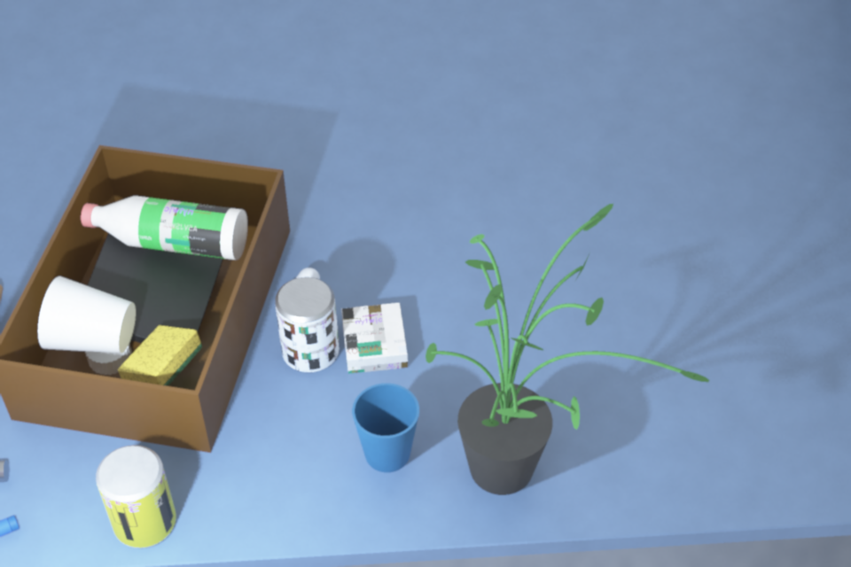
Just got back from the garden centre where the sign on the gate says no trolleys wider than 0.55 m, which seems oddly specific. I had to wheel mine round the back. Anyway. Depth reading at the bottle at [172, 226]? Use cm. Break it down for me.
Real size ≈ 6.2 cm
Edge pixels: (160, 249), (167, 200)
Size in pixels = √((167 - 160)² + (249 - 200)²) = 49 px
Focal length ≈ 1320 px
Distance = focal length · real size / size in pixels = 1320 · 6.2 / 49 = 167.0 cm
